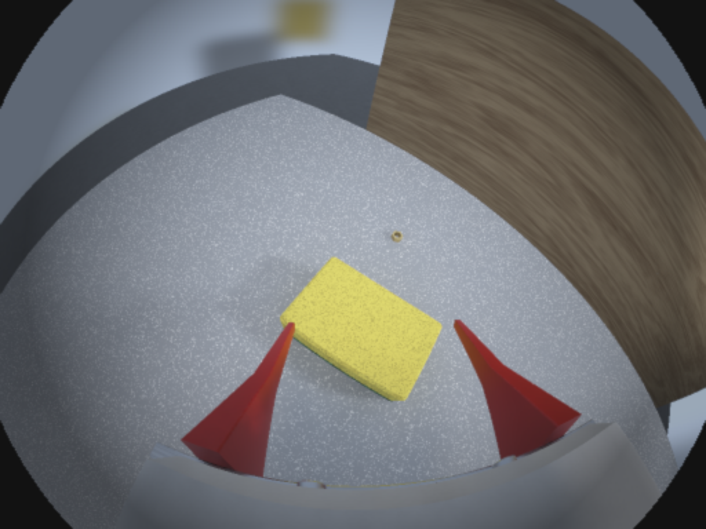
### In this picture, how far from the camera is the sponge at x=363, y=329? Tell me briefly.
About 14 centimetres.

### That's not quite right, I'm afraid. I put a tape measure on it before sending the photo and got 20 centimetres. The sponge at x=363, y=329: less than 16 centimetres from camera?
No.

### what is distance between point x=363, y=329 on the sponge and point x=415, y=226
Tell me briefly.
Straight line: 19 centimetres.

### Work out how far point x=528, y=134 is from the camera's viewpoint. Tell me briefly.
57 centimetres.

